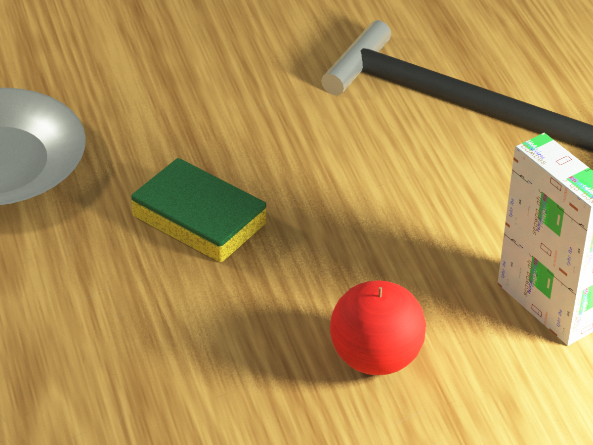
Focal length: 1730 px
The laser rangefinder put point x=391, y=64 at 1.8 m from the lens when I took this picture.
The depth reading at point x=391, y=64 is 1.8 m.
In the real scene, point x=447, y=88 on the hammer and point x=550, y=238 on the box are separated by 0.3 m, point to point.
